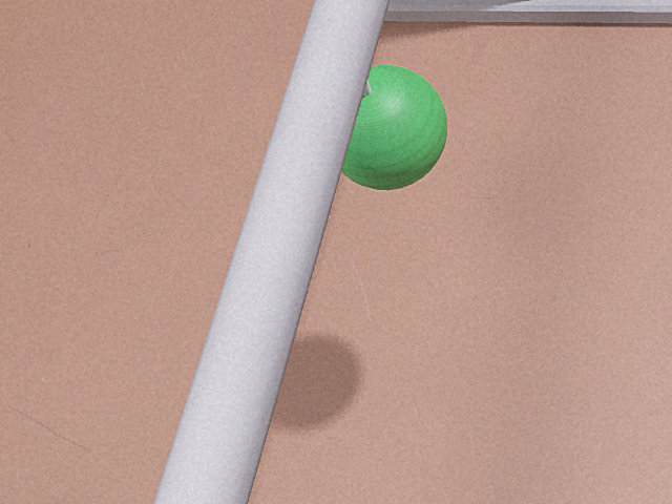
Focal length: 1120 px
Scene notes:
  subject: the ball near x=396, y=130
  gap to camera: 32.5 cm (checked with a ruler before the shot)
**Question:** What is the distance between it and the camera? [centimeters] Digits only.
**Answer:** 32.5

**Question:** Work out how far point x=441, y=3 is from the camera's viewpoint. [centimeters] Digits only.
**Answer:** 53.4

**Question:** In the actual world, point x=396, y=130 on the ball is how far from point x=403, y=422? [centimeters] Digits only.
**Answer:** 15.9

